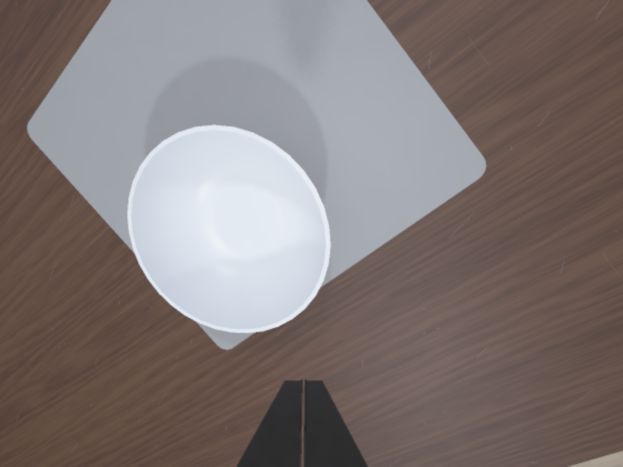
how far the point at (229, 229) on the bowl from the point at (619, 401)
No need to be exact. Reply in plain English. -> 34 centimetres
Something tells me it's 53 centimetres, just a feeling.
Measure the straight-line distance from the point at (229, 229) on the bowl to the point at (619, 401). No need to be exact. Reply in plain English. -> About 34 centimetres apart.
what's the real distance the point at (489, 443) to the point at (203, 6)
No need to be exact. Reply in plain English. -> Around 43 centimetres.
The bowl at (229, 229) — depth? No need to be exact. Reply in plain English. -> Somewhere near 30 centimetres.
